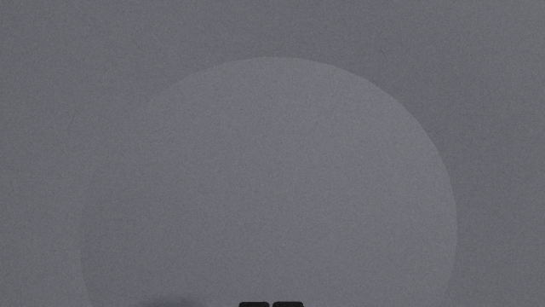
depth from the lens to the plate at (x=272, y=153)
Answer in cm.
The plate at (x=272, y=153) is at a depth of 12.6 centimetres.
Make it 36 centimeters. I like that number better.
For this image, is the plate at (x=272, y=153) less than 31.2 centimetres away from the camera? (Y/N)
Y.
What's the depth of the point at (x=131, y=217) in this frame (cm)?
The z-distance from the camera to the point at (x=131, y=217) is 12.6 centimetres.
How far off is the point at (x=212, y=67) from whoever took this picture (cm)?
In camera coordinates, the point at (x=212, y=67) has a depth of 11.9 centimetres.
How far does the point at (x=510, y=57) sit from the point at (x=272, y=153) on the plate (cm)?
As the crow flies, the point at (x=272, y=153) on the plate to the point at (x=510, y=57) is 8.6 centimetres.
